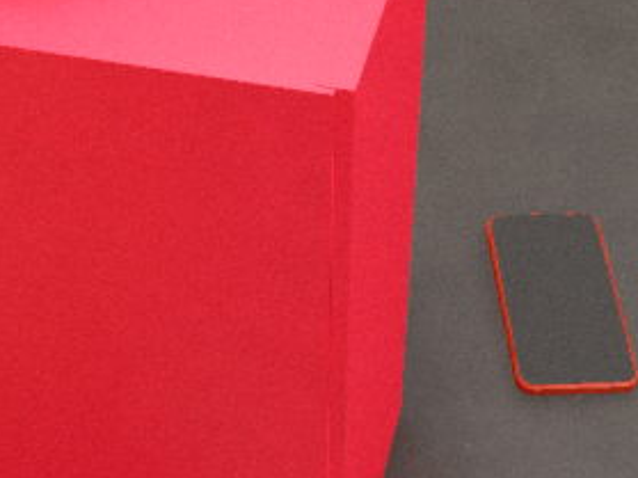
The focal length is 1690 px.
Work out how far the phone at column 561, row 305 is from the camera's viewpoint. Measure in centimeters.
101.8 cm
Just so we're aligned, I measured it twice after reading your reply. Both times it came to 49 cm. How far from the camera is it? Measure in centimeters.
49 cm
